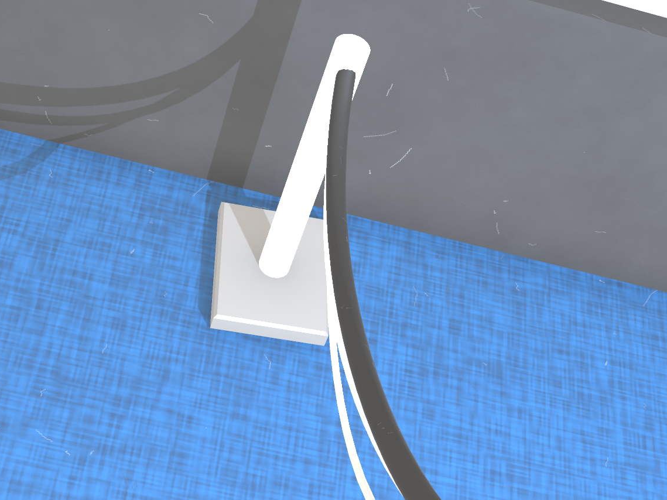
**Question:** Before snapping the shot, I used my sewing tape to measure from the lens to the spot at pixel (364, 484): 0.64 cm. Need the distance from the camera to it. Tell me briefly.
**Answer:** About 0.64 metres, going by the photo. Is 0.64 cm a typo?

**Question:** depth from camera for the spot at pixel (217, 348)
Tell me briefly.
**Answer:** About 0.96 metres.

